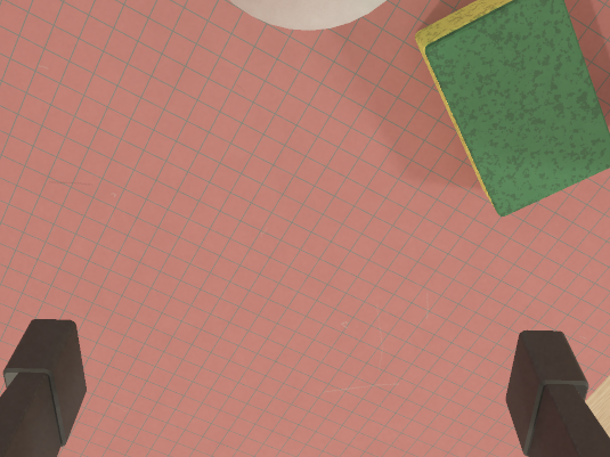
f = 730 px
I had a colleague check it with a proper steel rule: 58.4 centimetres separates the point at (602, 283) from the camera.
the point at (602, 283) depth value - 58.4 centimetres.
